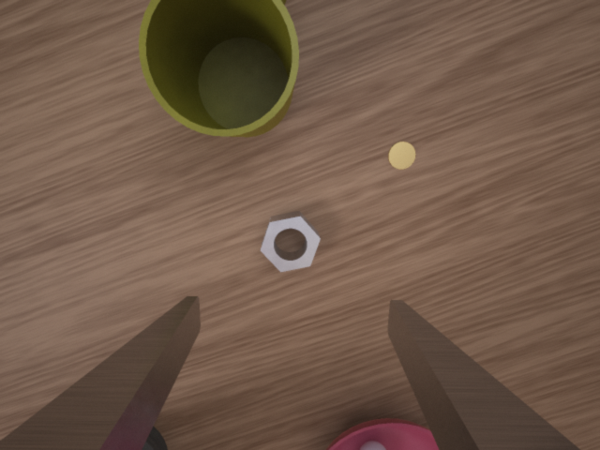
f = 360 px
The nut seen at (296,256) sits 269 millimeters from the camera.
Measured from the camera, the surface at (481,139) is 269 millimeters away.
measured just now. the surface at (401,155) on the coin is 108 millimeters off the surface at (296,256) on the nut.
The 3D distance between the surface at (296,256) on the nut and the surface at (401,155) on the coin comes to 108 millimeters.
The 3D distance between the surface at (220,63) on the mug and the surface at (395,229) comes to 175 millimeters.
